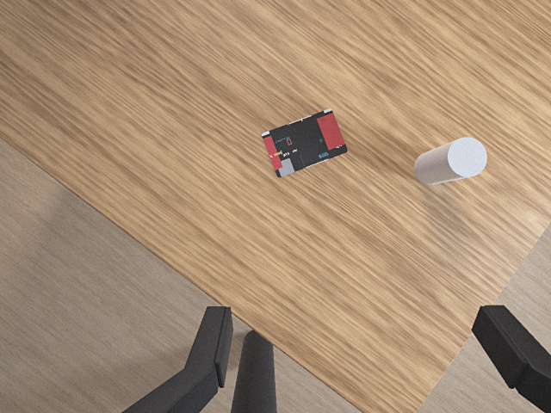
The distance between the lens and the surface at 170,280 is 937 millimeters.
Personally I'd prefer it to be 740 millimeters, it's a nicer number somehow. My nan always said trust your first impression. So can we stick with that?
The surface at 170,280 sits 937 millimeters from the camera.
